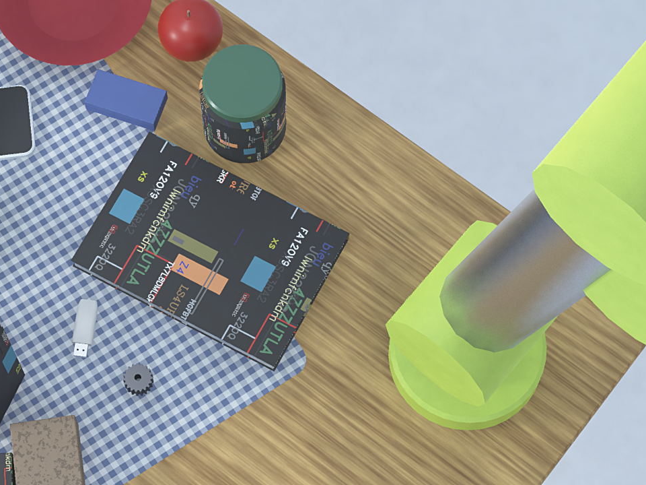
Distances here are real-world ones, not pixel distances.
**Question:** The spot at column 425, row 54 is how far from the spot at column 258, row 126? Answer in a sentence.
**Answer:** A string stretched from the spot at column 258, row 126 to the spot at column 425, row 54 would measure 0.93 m.

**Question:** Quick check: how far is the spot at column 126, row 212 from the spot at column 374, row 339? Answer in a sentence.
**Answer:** Between the spot at column 126, row 212 and the spot at column 374, row 339, the distance is 0.26 m.

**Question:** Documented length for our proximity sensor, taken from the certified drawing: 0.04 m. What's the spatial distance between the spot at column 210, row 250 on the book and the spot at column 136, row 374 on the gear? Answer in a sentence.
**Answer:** The 3D distance between the spot at column 210, row 250 on the book and the spot at column 136, row 374 on the gear comes to 0.13 m.

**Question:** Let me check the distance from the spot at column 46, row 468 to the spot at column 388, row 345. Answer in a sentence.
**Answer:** The vector from the spot at column 46, row 468 to the spot at column 388, row 345 has a length of 0.33 m.

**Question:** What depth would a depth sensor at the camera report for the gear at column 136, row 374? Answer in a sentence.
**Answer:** The distance from the camera to the gear at column 136, row 374 is 1.83 m.

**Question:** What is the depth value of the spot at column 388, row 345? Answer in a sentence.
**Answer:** The range from the camera to the spot at column 388, row 345 is 1.86 m.

